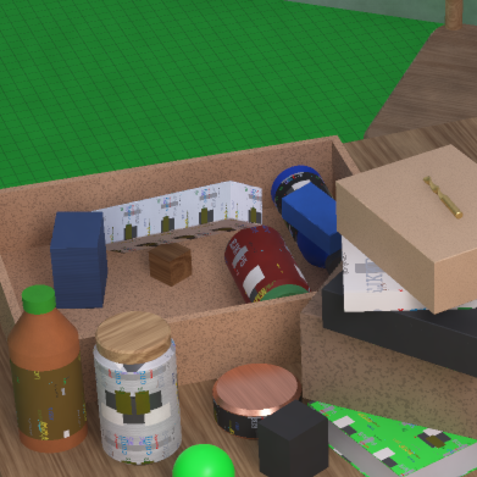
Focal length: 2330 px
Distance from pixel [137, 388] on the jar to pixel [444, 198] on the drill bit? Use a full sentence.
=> Pixel [444, 198] on the drill bit and pixel [137, 388] on the jar are 0.33 meters apart.
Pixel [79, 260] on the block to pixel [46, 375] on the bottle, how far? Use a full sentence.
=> Measured in 3D, the distance from pixel [79, 260] on the block to pixel [46, 375] on the bottle is 0.24 meters.
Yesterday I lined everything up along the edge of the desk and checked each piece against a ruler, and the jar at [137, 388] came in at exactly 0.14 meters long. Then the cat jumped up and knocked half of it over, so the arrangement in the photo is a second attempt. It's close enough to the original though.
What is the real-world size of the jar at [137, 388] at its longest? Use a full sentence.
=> The true length of the jar at [137, 388], not its pixel size, is 0.14 meters.
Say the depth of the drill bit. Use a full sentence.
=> Along the camera's viewing axis, the drill bit is 2.02 meters out.
